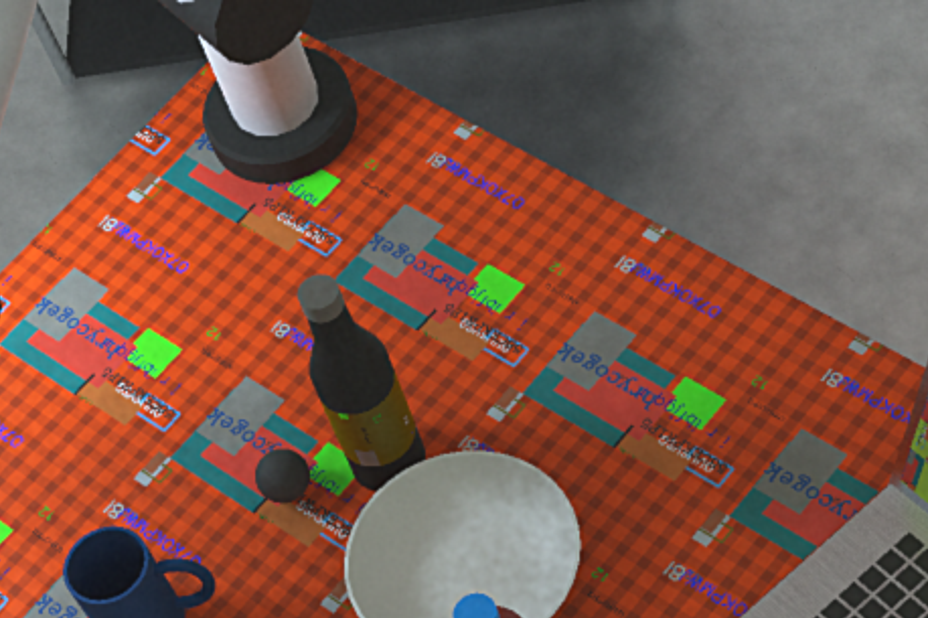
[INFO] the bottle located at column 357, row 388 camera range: 1.78 m.
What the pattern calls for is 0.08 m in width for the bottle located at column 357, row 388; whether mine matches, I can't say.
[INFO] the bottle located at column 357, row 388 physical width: 0.06 m.
